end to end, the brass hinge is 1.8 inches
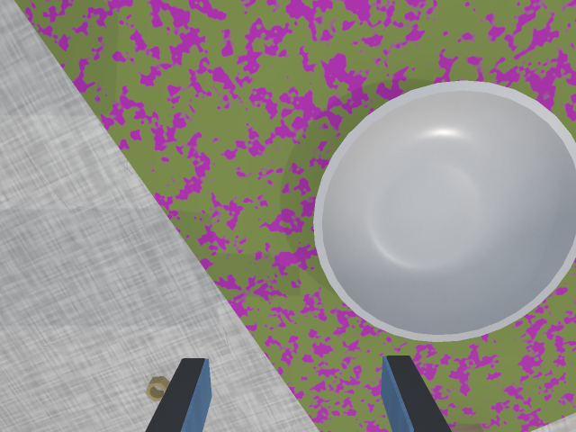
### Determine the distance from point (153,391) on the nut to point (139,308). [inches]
1.7 inches

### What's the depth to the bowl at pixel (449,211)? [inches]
6 inches

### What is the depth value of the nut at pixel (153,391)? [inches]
7.2 inches

